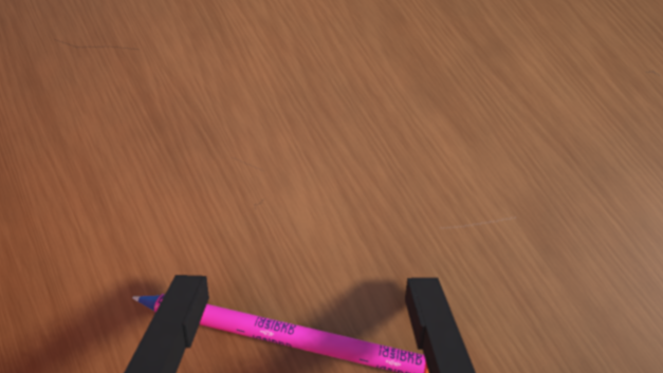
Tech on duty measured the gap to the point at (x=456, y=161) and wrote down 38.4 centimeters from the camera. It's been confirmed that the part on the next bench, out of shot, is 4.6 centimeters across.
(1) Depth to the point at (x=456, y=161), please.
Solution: 38.4 centimeters
